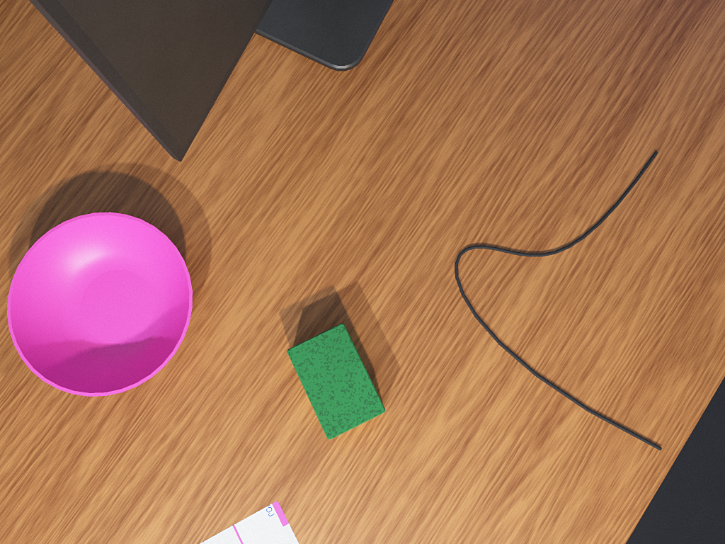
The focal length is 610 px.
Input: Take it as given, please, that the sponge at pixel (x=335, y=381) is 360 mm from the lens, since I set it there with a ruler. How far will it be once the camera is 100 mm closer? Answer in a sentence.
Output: Going by the figure you gave, it's 260 mm.
